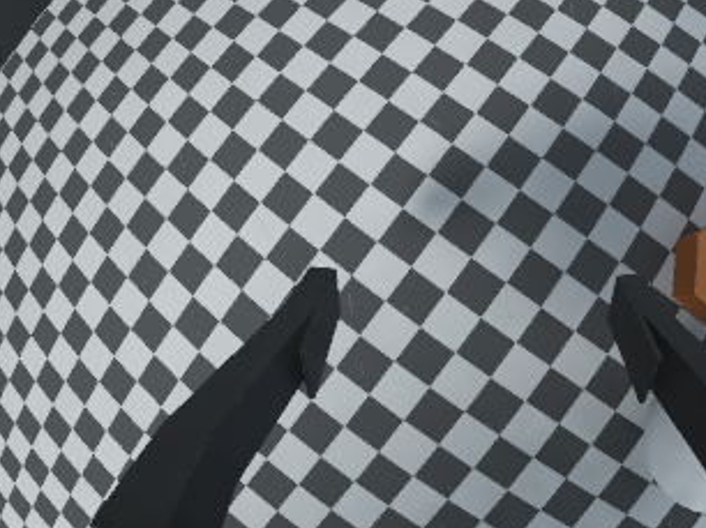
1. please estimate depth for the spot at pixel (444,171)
about 18.9 centimeters
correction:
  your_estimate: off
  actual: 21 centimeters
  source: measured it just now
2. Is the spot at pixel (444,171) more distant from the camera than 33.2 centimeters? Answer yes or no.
no
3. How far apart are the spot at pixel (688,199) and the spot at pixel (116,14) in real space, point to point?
about 33.3 centimeters
